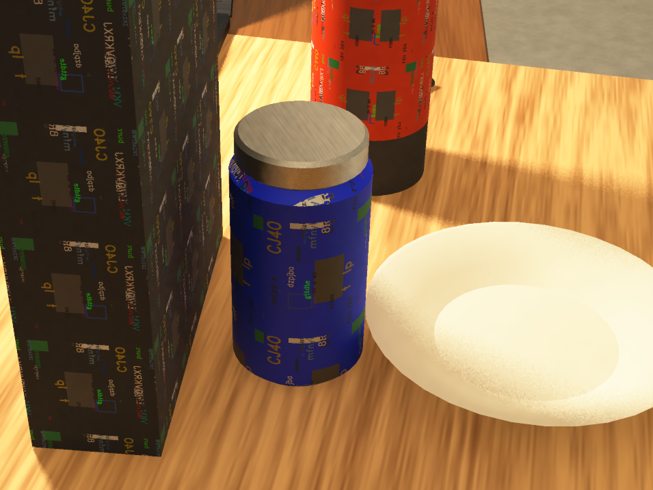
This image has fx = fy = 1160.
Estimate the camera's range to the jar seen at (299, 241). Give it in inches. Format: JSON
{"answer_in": 20.8}
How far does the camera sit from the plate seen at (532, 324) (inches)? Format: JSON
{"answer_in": 24.6}
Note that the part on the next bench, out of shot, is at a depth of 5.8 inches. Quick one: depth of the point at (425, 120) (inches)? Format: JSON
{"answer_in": 28.8}
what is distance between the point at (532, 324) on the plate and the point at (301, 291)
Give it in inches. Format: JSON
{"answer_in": 5.9}
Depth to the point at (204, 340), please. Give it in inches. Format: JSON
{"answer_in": 24.1}
